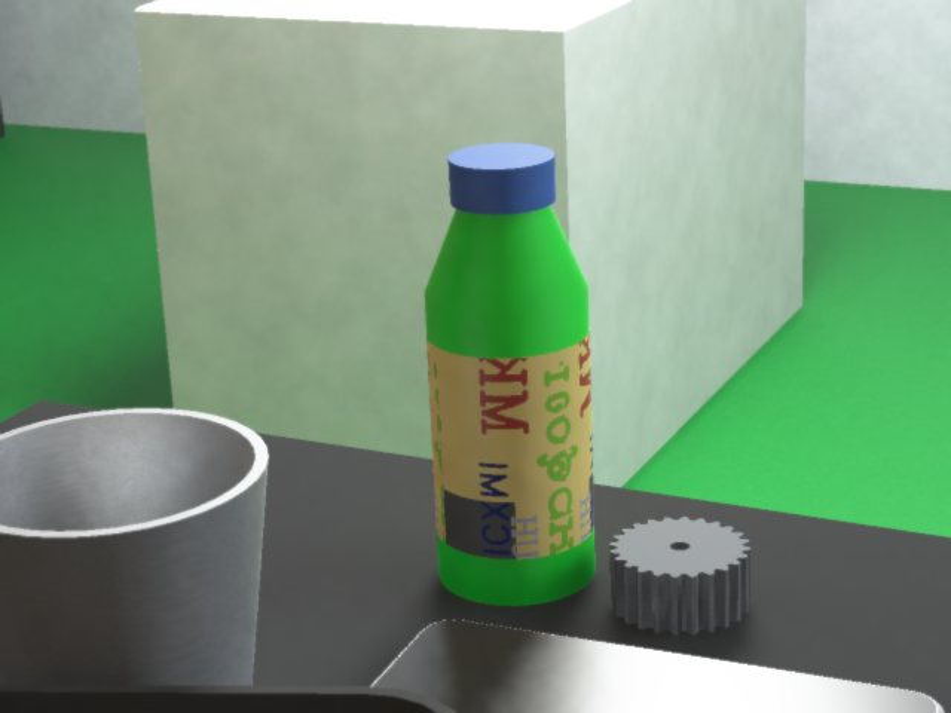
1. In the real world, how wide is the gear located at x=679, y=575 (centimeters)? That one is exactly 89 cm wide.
Roughly 3.9 cm. The 89 cm figure must have the wrong number or unit.
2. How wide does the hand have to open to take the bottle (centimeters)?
approximately 4.7 cm
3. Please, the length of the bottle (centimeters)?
approximately 13.4 cm
